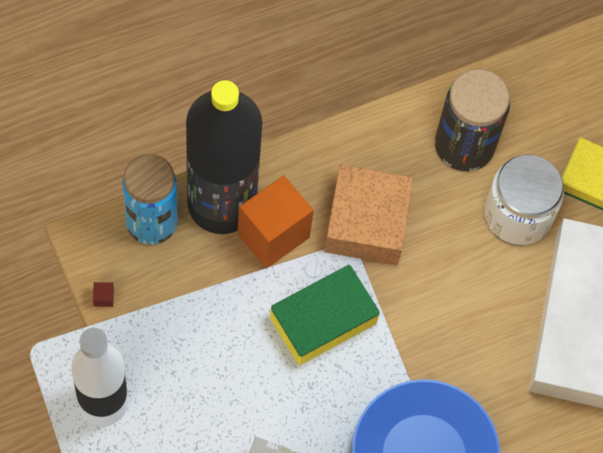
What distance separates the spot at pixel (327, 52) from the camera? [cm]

319 centimeters

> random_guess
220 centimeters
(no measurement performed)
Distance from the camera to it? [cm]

319 centimeters

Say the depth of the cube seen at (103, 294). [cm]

229 centimeters

